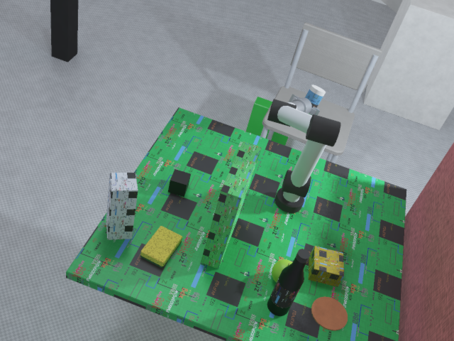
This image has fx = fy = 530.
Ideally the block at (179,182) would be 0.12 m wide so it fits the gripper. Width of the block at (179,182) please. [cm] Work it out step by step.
Distance ≈ 160.1 cm
Opposite edges: (170, 180), (188, 185)
Apparent size = √((188 - 170)² + (185 - 180)²) = 19 px
Real size = distance × apparent size / focal length = 160.1 × 19 / 530 = 5.7 cm
